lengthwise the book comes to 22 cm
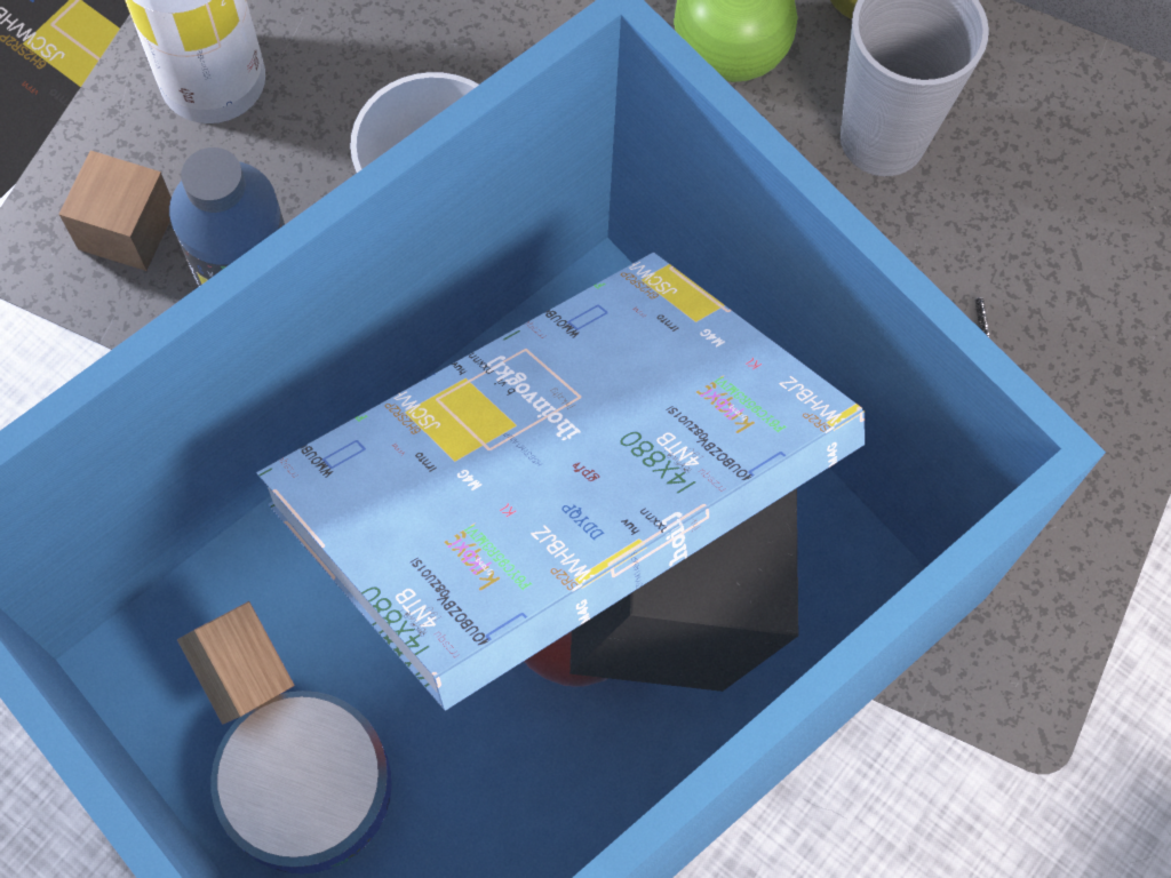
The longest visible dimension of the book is 22 cm.
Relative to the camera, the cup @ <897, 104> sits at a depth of 96 cm.
